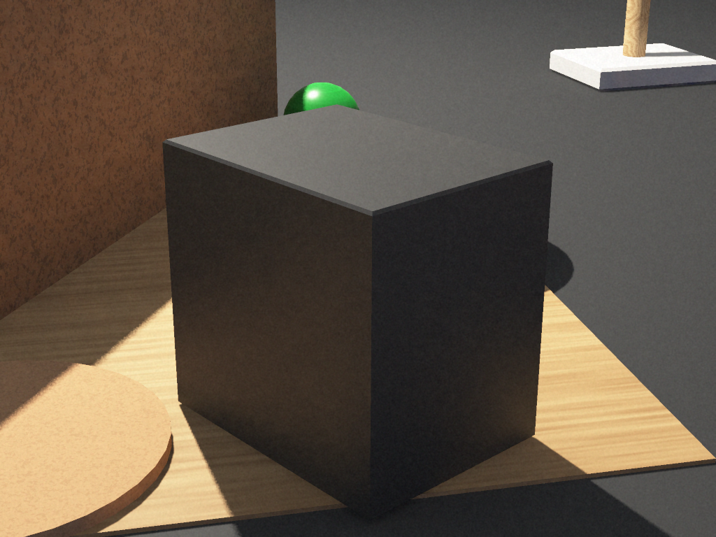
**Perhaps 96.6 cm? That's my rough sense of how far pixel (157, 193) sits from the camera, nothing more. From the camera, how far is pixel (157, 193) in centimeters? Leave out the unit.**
50.5

